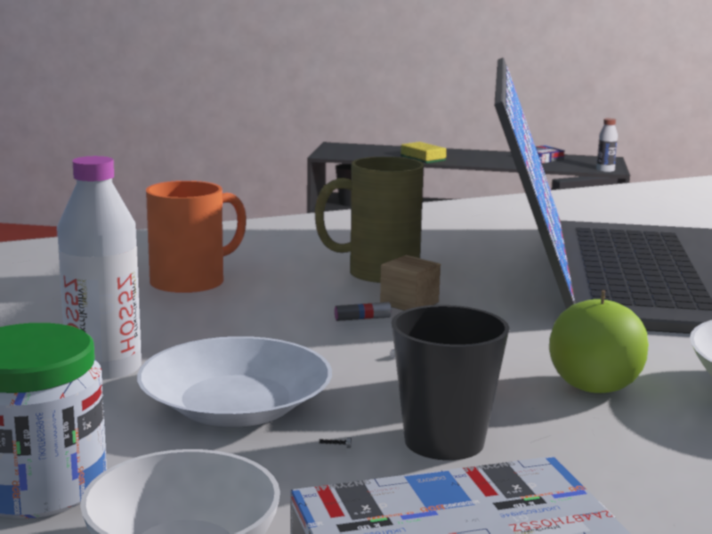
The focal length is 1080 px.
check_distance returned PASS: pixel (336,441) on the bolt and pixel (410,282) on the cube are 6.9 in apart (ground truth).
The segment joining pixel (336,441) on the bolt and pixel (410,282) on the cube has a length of 6.9 in.
